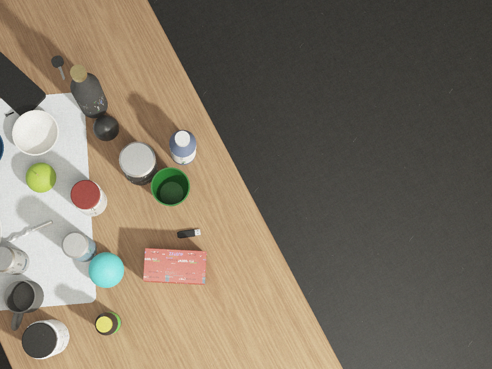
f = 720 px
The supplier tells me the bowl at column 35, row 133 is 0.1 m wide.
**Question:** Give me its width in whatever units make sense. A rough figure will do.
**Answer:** 0.1 m

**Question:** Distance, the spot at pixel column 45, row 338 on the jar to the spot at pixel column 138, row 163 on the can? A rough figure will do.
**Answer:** Roughly 0.4 m

